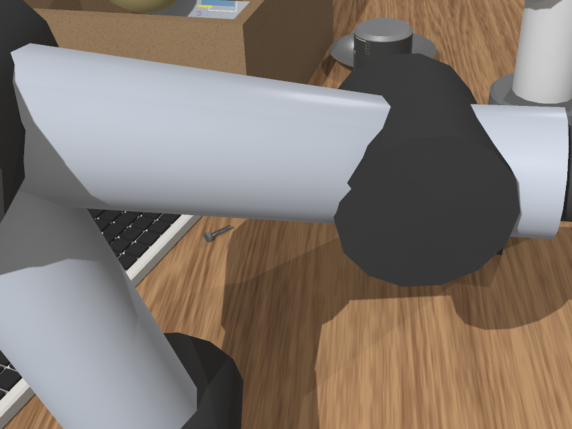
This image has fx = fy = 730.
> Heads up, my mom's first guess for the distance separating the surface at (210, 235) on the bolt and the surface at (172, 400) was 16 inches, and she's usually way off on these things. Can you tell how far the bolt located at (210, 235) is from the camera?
27.5 inches.
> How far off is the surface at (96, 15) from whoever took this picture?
29.5 inches.
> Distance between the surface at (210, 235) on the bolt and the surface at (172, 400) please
13.9 inches.
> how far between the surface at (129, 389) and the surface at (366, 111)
6.6 inches.
